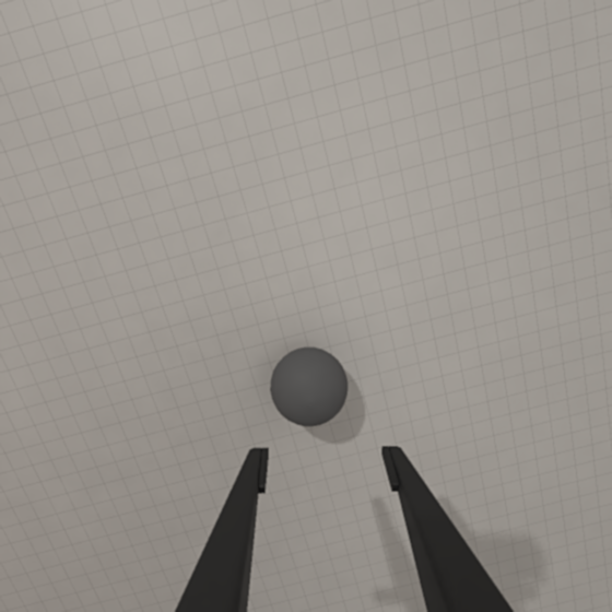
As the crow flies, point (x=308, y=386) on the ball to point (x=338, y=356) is 6 cm.
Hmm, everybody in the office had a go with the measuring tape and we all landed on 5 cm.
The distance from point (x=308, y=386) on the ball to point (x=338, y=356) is 5 cm.
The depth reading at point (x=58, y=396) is 25 cm.
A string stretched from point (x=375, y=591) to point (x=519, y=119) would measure 35 cm.
